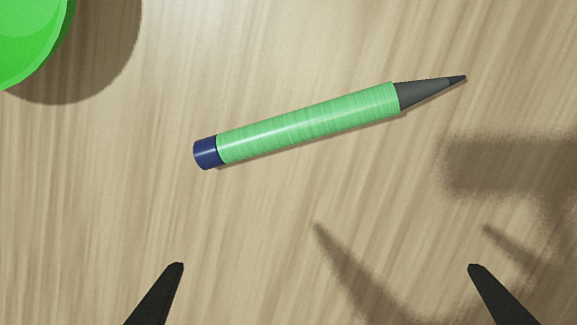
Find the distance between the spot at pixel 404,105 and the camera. approx. 0.177 m
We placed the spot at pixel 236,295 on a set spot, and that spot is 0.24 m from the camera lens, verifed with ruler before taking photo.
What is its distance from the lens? 0.24 m
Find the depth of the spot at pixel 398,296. approx. 0.226 m
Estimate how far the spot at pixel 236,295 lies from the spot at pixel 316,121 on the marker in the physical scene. approx. 0.13 m
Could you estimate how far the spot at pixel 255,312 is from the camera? approx. 0.242 m
